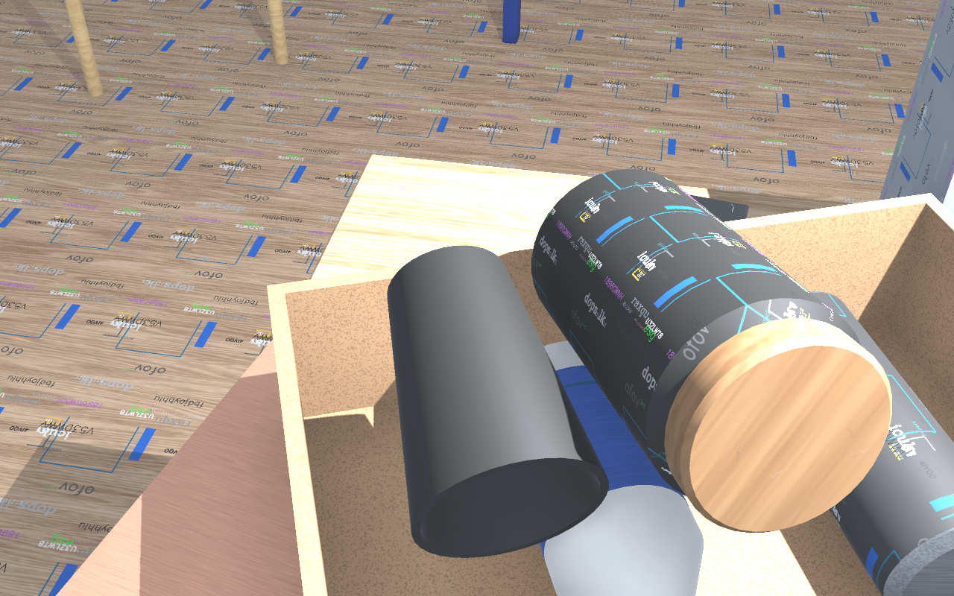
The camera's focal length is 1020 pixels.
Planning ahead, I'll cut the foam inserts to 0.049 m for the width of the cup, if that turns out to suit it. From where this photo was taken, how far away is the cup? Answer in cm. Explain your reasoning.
Real size ≈ 5.6 cm
Endpoints: (402, 437), (552, 364)
Size in the image = √((552 - 402)² + (437 - 364)²) = 167 px
Distance from the camera = focal length · real size / size in the image = 1020 · 5.6 / 167 = 34.2 cm
